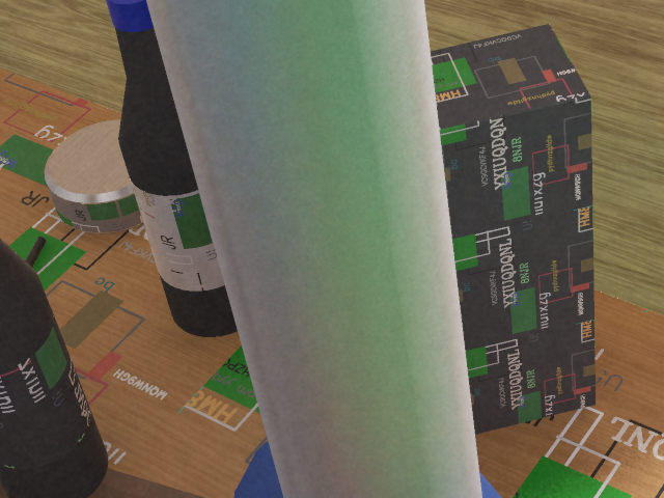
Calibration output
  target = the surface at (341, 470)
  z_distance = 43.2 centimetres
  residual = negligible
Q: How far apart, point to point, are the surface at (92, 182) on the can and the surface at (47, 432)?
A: roughly 20.4 centimetres
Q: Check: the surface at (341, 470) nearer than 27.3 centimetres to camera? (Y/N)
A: N
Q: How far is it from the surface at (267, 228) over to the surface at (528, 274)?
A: roughly 26.1 centimetres
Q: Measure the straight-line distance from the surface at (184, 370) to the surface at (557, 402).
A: roughly 19.1 centimetres
